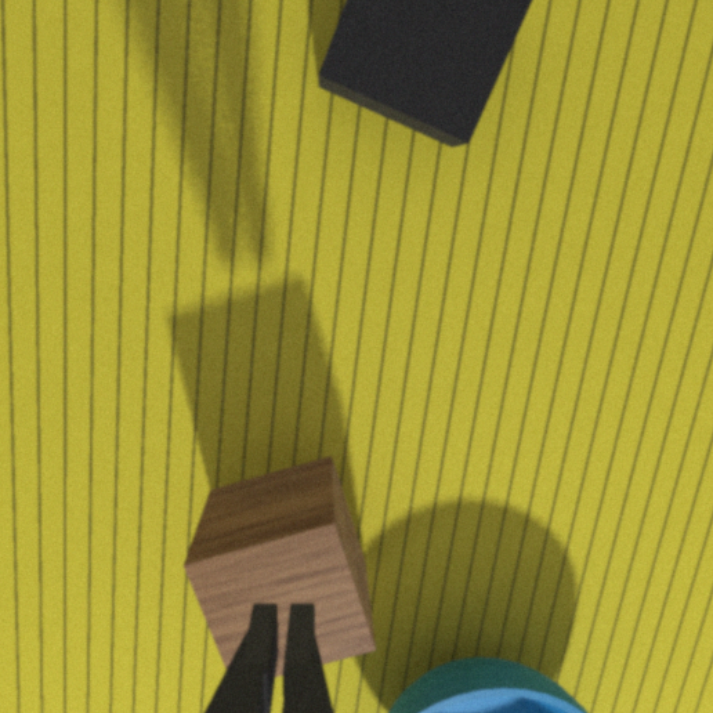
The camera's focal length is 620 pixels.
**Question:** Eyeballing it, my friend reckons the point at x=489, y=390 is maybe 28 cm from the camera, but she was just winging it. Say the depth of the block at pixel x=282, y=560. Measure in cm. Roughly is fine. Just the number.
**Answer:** 17

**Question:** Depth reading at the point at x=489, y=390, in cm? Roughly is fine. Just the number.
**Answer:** 21

